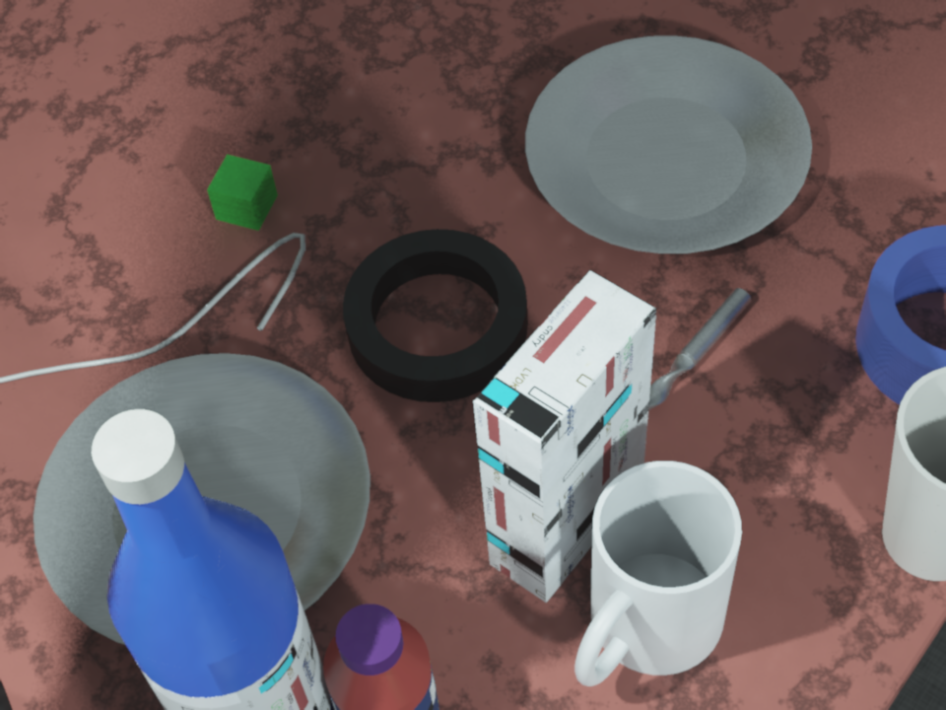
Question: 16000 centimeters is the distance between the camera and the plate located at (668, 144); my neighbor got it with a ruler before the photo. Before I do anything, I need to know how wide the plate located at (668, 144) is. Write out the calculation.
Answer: 16000 centimeters can't be right, so I'll go by the picture.
Depth ~ 99.7 cm
Opposite edges: (525, 144), (811, 144)
Size in the image = 811 - 525 = 286 px
Focal length ~ 1580 px
Actual size = depth * size in the image / focal length = 99.7 * 286 / 1580 = 18.0 cm
